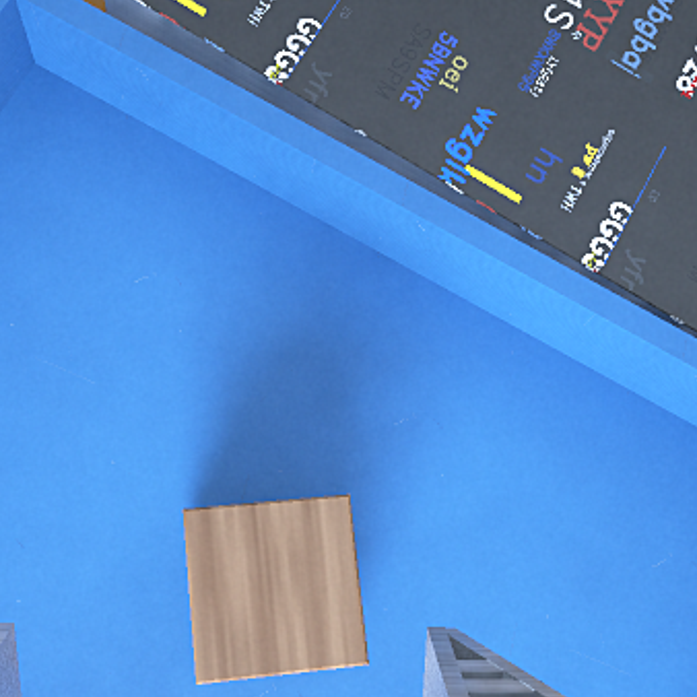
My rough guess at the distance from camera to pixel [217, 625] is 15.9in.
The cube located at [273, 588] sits 6.9in from the camera.
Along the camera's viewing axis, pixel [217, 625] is 6.8in out.
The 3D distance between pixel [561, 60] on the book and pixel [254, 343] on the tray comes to 4.4in.
